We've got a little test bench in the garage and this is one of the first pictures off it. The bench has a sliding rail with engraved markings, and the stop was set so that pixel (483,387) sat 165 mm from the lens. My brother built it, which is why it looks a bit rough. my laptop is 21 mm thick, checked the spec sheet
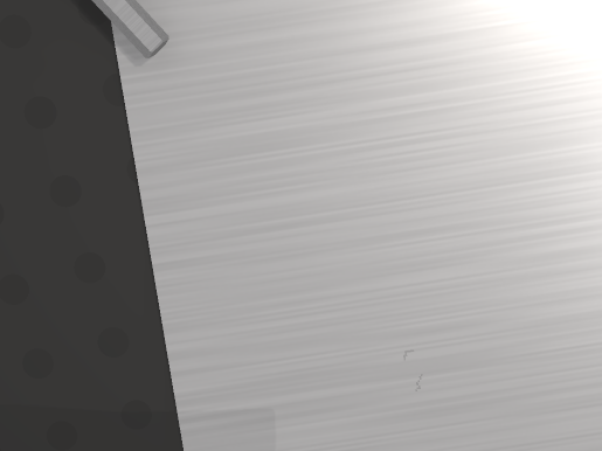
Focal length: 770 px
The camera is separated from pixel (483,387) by 165 mm.
